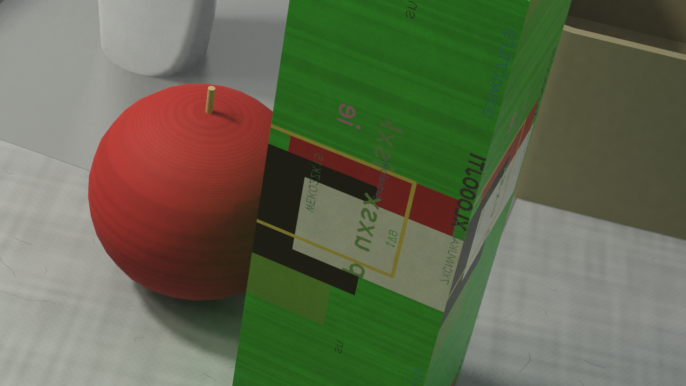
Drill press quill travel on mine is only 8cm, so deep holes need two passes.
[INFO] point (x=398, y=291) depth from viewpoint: 41cm
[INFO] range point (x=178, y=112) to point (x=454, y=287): 13cm
